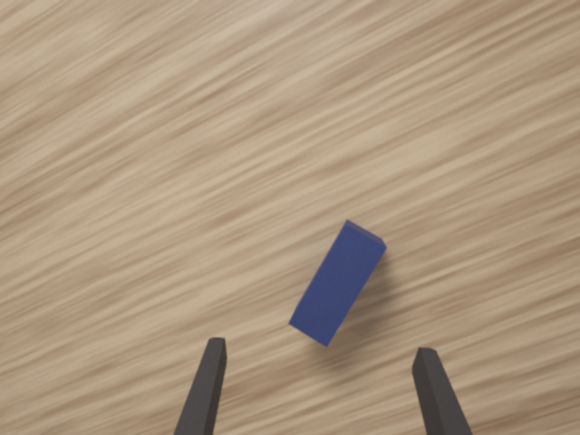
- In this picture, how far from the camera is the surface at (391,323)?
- 0.252 m
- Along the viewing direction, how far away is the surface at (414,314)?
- 0.249 m
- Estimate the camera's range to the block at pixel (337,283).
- 0.217 m
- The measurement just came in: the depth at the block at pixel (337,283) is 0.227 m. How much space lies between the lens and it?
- 0.227 m
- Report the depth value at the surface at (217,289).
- 0.283 m
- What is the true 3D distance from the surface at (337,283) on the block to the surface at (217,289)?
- 0.101 m
